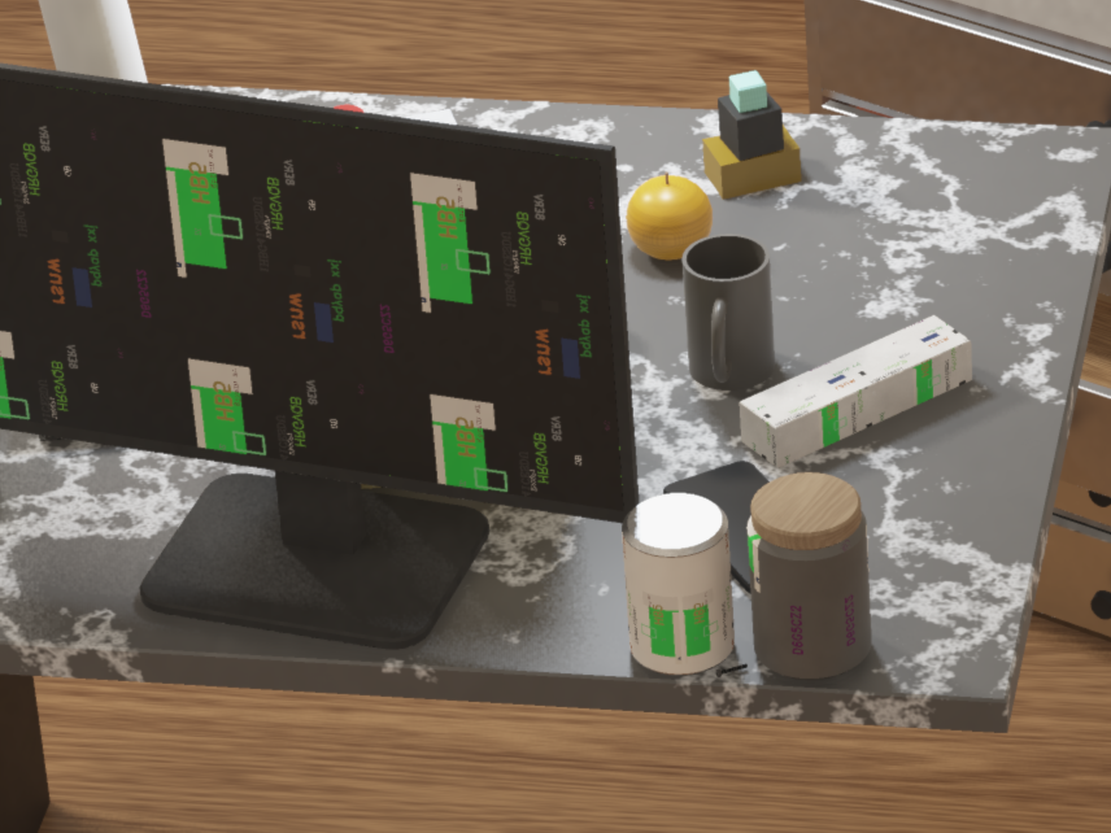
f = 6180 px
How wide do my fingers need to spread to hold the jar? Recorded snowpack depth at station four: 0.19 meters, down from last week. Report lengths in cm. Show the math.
Distance: about 428.4 cm
Edge pixels: (750, 578), (867, 573)
Size in the image = sqrt((867 - 750)^2 + (578 - 573)^2) = 117 px
True size = distance * size in the image / focal length = 428.4 * 117 / 6180 = 8.1 cm
